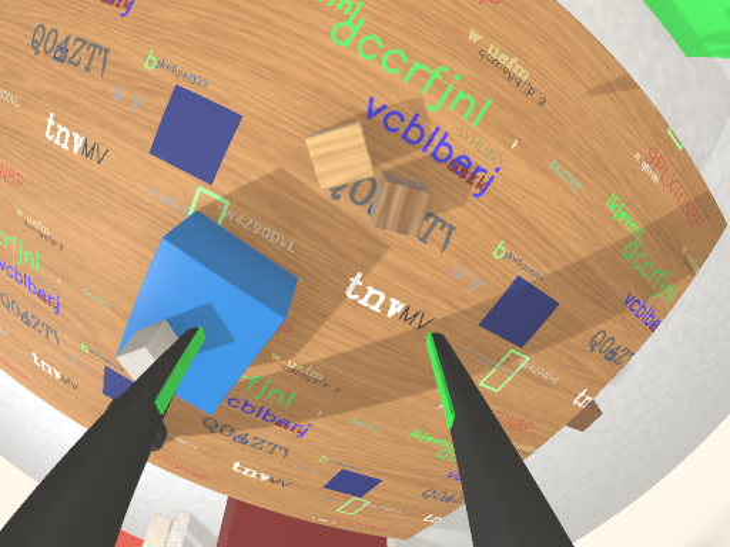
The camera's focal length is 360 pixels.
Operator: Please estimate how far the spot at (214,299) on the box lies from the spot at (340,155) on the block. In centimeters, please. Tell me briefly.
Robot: Just about 13 centimetres.
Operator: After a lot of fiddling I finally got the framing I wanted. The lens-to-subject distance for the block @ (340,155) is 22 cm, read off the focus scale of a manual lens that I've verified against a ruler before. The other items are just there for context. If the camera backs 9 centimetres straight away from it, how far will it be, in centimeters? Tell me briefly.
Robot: That comes to 31 centimetres.
